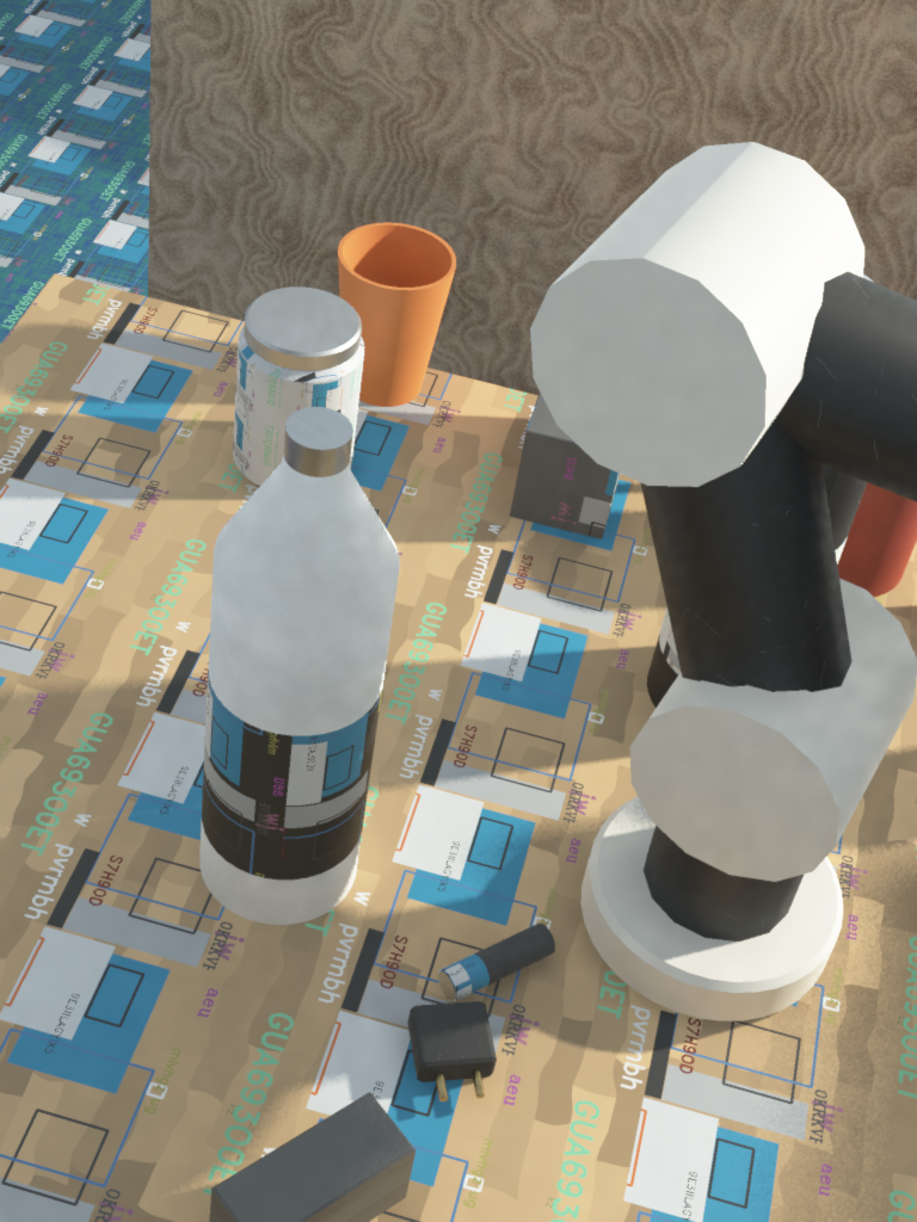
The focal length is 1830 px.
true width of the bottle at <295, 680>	3.3 inches
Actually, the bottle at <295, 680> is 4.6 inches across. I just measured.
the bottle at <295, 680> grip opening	4.6 inches
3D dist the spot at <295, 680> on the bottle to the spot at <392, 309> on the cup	25.4 inches
